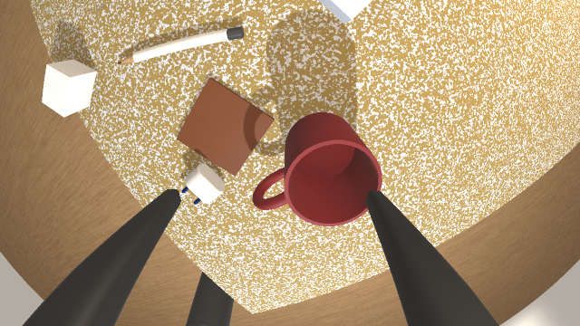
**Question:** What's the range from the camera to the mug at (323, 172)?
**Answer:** 26.2 cm

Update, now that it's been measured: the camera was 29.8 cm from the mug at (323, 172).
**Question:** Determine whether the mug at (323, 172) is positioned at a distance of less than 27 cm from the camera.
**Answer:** no

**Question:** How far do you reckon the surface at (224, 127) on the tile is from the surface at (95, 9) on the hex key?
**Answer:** 23.8 cm

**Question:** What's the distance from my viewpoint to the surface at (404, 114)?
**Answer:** 27.2 cm

